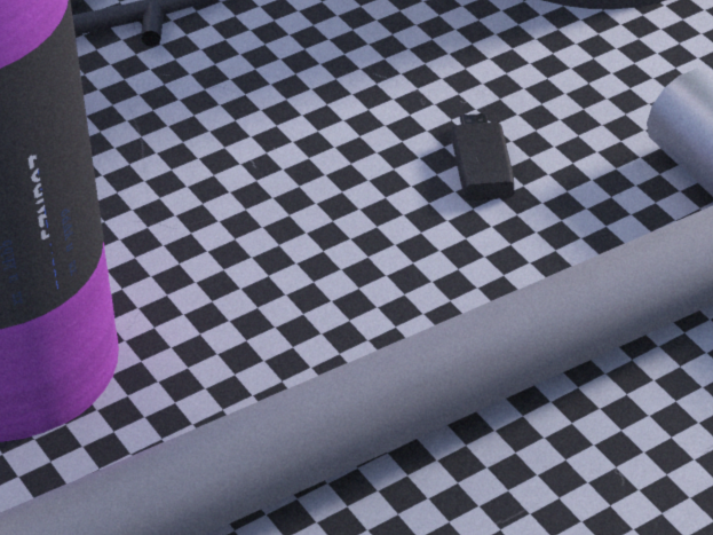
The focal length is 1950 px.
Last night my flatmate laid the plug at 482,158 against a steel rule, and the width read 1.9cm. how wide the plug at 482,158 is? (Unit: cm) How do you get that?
Actual size = 1.9 cm (as stated)
So the width is 1.9 cm.
